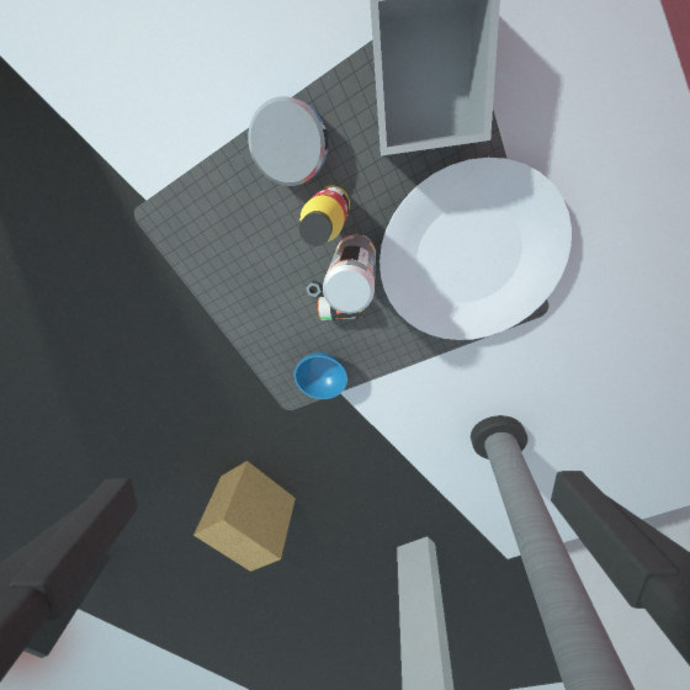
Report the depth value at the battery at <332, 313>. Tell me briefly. Approximately 19.1in.
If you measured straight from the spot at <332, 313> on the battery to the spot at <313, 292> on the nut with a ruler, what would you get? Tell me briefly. ~1.7in
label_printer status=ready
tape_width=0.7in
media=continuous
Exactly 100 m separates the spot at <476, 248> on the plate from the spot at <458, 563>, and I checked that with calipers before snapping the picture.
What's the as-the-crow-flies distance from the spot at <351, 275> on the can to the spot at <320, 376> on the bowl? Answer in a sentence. That's roughly 10.4in.
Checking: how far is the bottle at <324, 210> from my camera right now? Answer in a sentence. It's 13.3in away.
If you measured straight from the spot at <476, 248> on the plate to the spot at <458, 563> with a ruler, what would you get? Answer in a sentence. It looks closer to 103.6in, so I'd double-check that 100 m.
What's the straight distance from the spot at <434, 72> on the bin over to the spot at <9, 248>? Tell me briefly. About 74.9in, straight-line.
